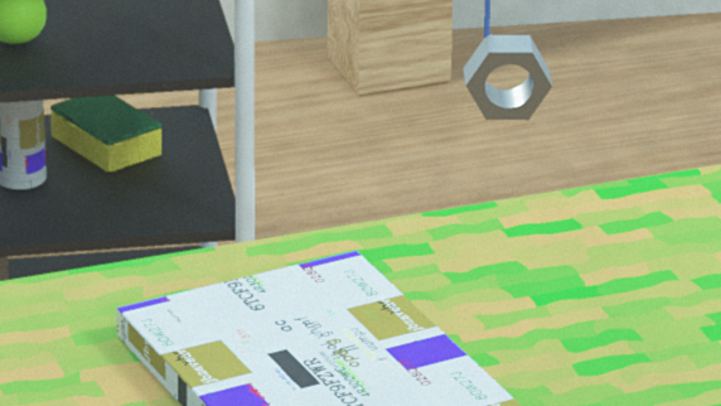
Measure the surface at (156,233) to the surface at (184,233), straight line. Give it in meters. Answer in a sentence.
Between the surface at (156,233) and the surface at (184,233), the distance is 0.03 meters.

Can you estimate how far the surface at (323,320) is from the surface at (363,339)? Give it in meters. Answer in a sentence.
A straight line from the surface at (363,339) to the surface at (323,320) would be 0.03 meters long.

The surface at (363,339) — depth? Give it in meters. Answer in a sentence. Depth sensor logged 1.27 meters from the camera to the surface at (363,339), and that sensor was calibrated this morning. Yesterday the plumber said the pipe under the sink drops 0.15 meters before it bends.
The range from the camera to the surface at (363,339) is 1.27 meters.

